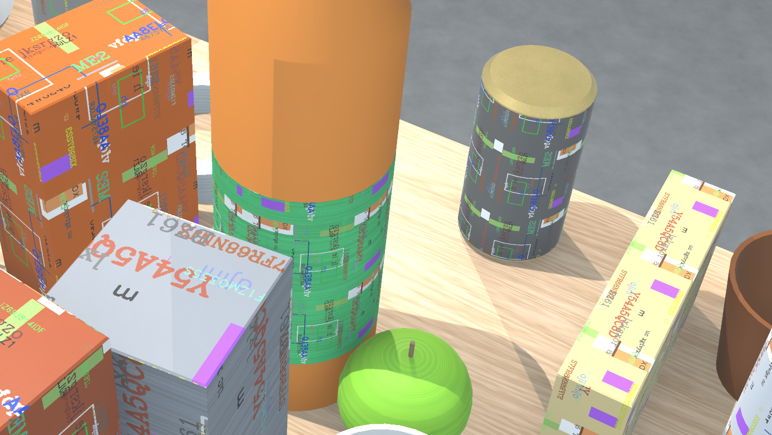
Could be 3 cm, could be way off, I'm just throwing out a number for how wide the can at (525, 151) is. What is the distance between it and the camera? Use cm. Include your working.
Actual size ≈ 6.4 cm
Opposite edges: (470, 144), (579, 162)
Size in pixels = √((579 - 470)² + (162 - 144)²) = 110 px
Focal length ≈ 1180 px
Distance = focal length × actual size / size in pixels = 1180 × 6.4 / 110 = 68.7 cm
